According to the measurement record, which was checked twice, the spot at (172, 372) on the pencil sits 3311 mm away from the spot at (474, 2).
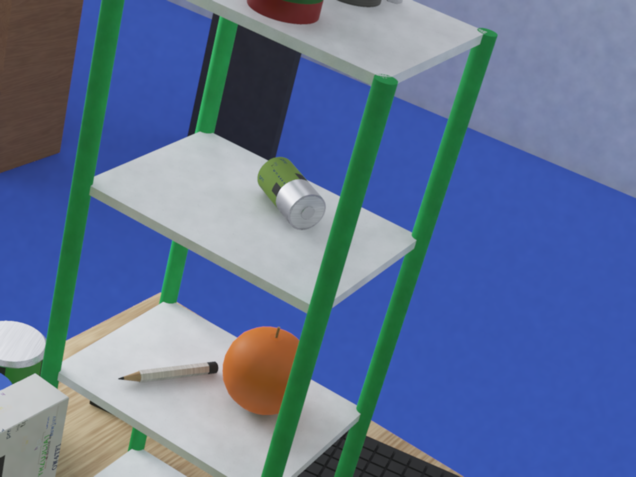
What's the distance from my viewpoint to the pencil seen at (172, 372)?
1115 mm
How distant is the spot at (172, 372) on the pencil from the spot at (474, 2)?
3311 mm
